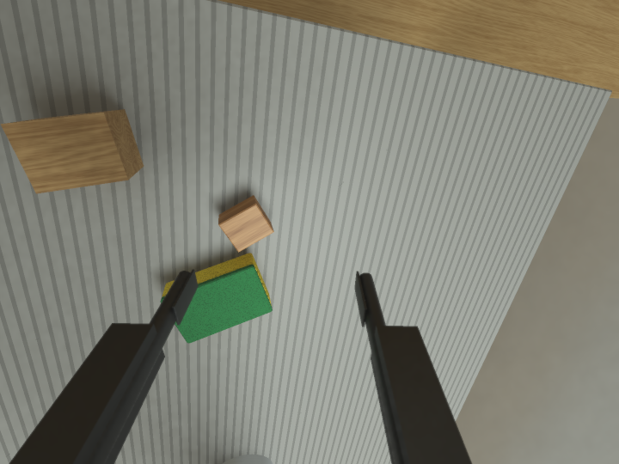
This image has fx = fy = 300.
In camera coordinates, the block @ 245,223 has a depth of 256 mm.
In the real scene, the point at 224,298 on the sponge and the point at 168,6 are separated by 225 mm, point to point.
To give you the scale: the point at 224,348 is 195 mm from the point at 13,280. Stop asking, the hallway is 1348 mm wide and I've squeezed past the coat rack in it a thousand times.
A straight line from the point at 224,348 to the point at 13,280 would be 195 mm long.
